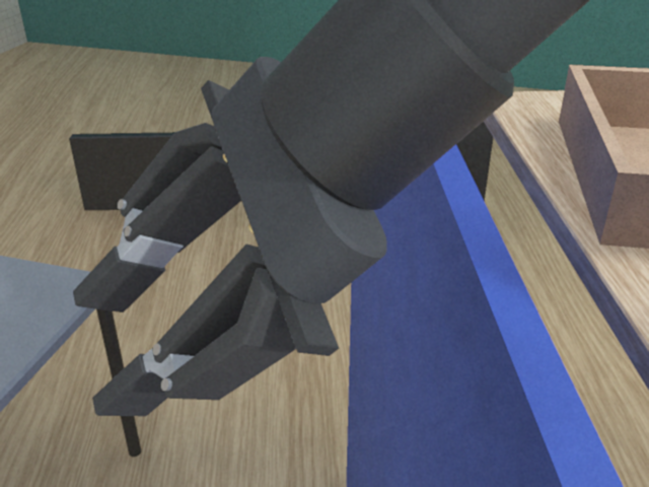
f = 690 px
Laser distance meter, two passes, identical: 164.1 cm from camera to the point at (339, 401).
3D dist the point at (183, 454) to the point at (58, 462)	26.7 cm.
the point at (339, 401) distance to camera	164.1 cm.
